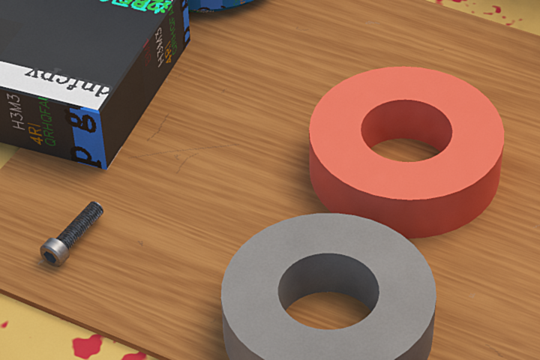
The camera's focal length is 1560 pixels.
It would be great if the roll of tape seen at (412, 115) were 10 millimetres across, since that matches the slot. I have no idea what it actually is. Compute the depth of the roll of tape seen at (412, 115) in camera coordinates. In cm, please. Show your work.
Physical span ≈ 6.6 cm
Endpoints: (309, 152), (502, 152)
Apparent span = 502 - 309 = 193 px
Depth = focal length * physical span / apparent span = 1560 * 6.6 / 193 = 53.3 cm
